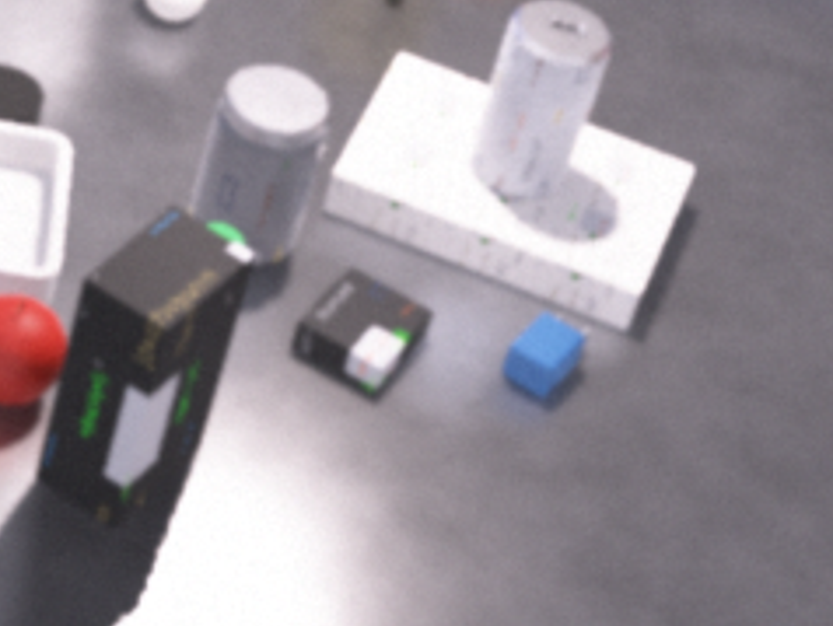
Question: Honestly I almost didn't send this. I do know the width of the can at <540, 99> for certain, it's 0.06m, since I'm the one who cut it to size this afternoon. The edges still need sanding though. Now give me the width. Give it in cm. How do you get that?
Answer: Actual size = 6.0 cm (your figure)
No estimate is needed, so the answer is 6.0 cm.
